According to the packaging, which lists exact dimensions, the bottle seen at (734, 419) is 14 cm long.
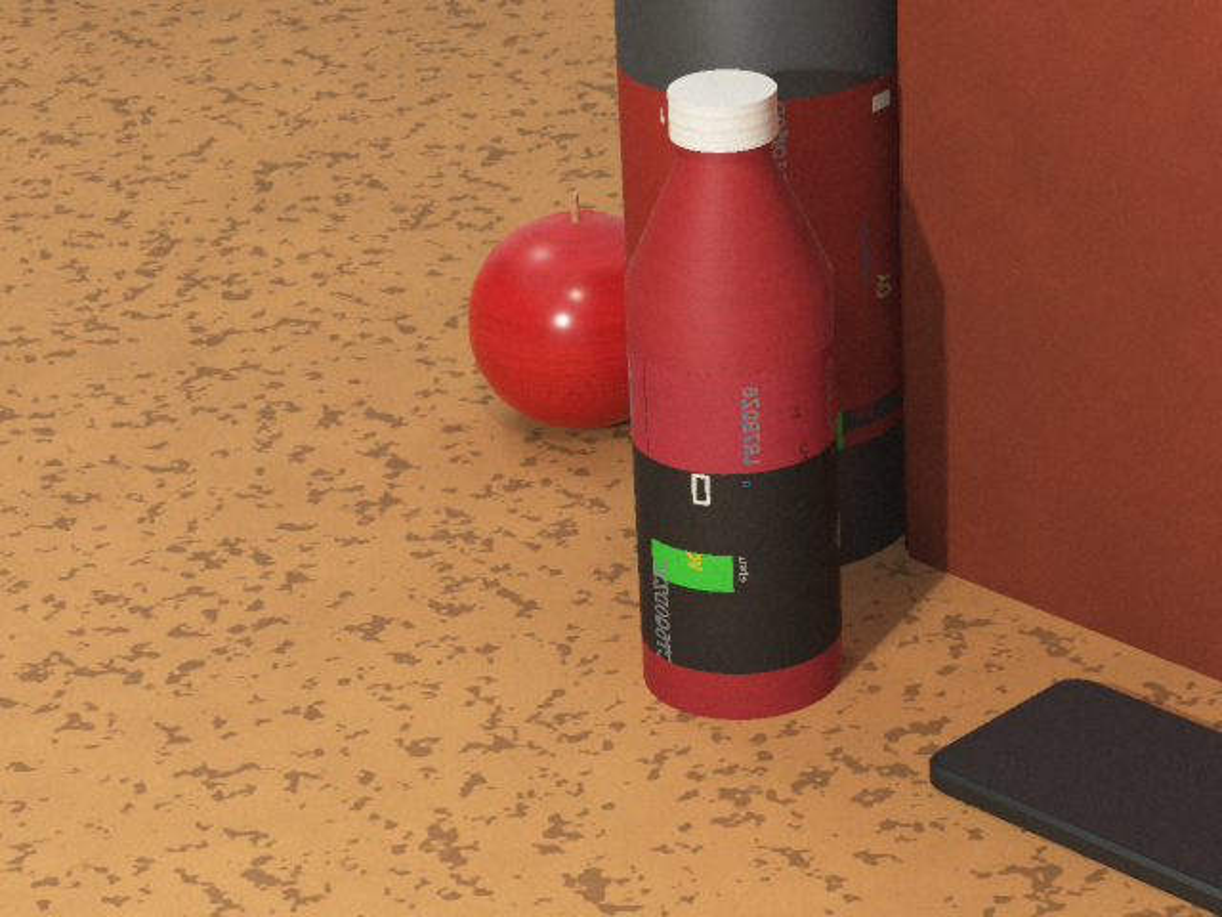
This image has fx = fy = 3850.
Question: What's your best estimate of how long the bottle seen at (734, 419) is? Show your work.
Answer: Physical size ≈ 14.0 cm (given)
No estimate is needed, so the answer is 14.0 cm.
